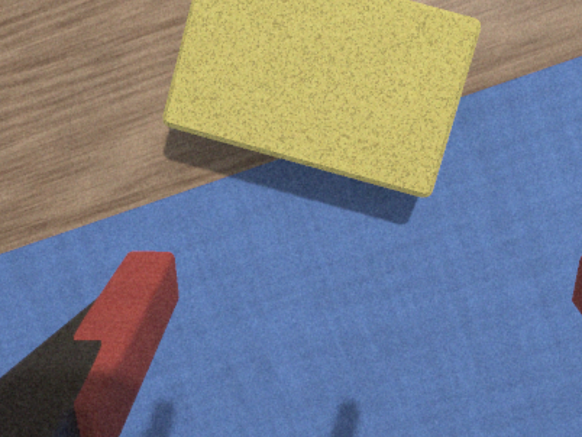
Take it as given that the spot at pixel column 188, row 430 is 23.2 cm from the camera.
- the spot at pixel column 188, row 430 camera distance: 23.2 cm.
